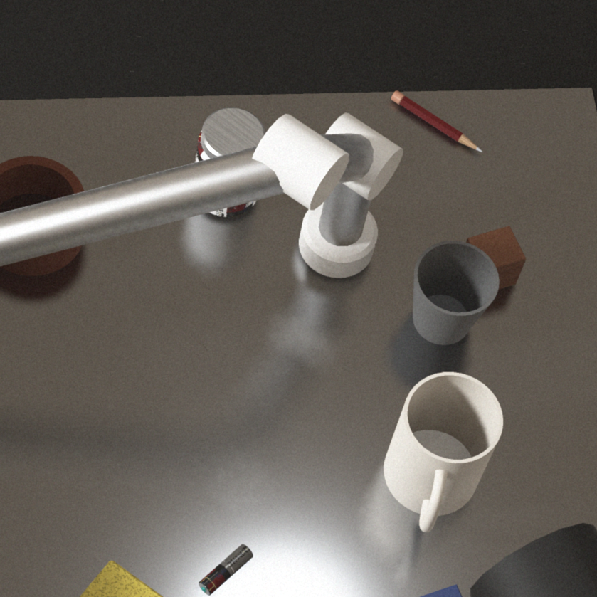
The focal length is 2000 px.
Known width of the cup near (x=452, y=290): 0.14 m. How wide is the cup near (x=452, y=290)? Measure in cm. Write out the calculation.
Physical span = 14.0 cm, as given
No estimate is needed, so the answer is 14.0 cm.
